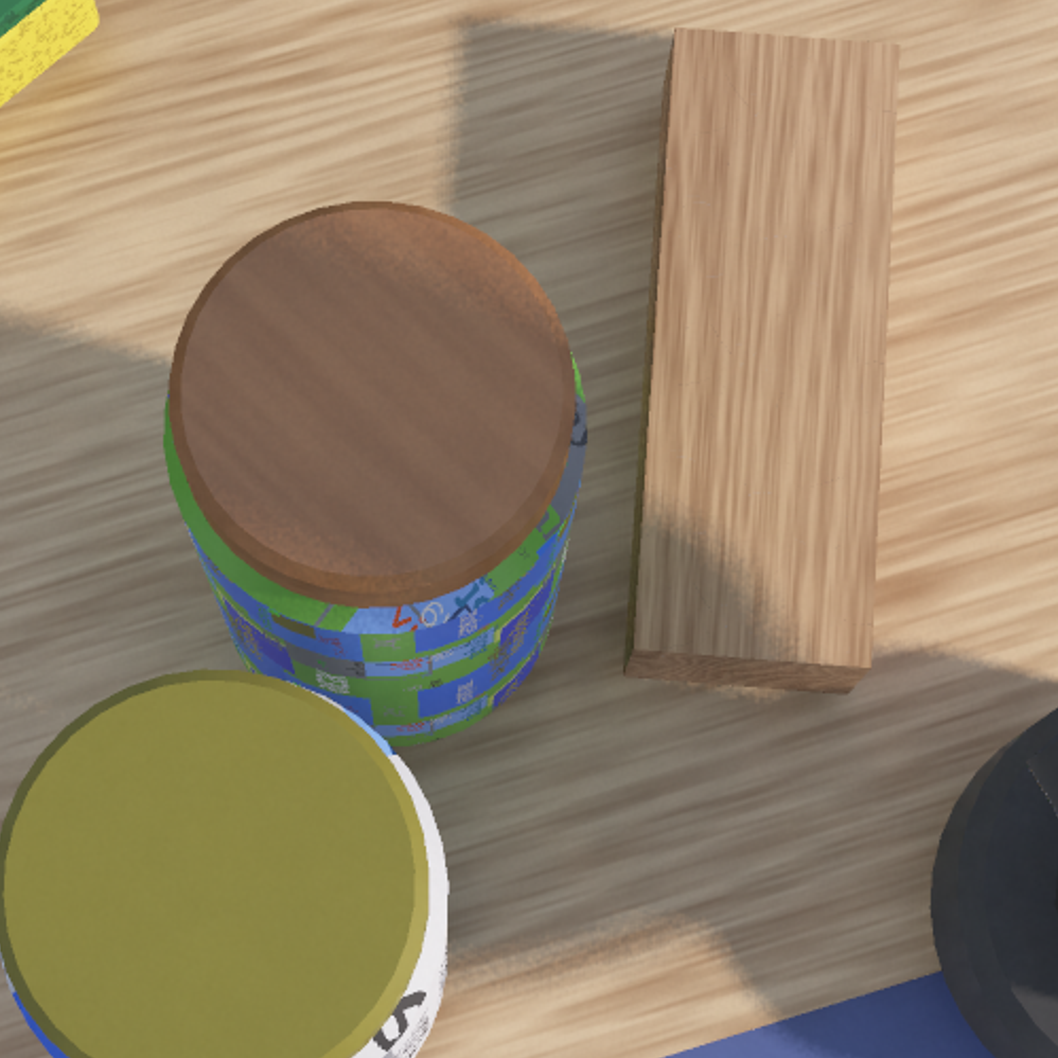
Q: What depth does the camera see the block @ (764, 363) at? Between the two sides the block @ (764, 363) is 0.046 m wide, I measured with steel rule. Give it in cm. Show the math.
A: Physical span ≈ 4.6 cm, as given
Edges: (644, 353), (883, 369)
Apparent span = √((883 − 644)² + (369 − 353)²) = 240 px
Focal length ≈ 2620 px
Depth = focal length × physical span / apparent span = 2620 × 4.6 / 240 = 50.2 cm
